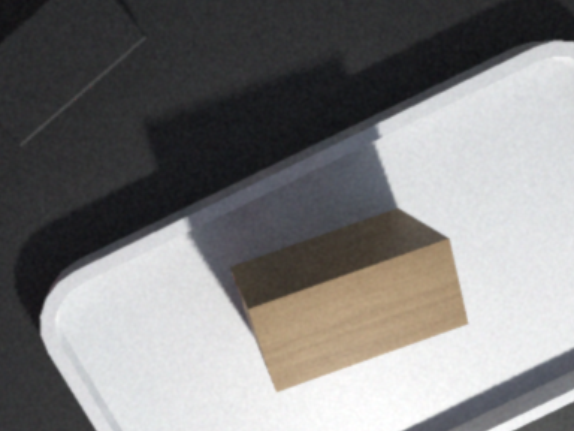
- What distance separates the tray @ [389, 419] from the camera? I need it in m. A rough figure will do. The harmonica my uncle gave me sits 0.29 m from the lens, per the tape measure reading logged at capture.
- 0.31 m
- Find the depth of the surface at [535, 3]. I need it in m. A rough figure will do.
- 0.28 m
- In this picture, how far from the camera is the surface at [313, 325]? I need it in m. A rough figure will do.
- 0.24 m
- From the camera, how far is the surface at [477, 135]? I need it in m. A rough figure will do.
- 0.28 m
